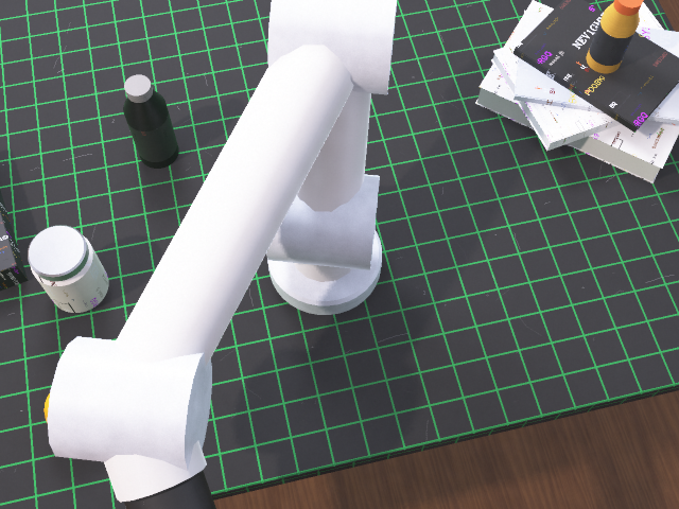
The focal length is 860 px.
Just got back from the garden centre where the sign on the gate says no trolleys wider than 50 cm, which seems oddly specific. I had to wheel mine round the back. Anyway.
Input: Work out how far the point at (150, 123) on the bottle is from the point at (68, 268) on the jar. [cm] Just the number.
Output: 20.2
